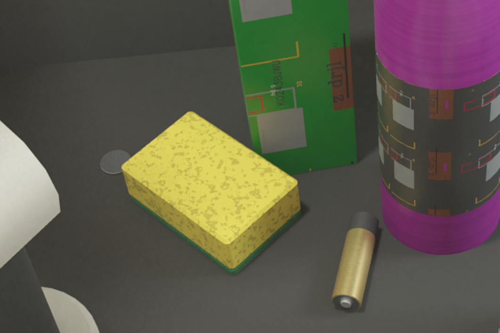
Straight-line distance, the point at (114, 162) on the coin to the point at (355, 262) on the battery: 20 cm.
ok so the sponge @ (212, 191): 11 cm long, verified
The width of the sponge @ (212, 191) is 8 cm.
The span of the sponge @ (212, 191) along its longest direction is 11 cm.
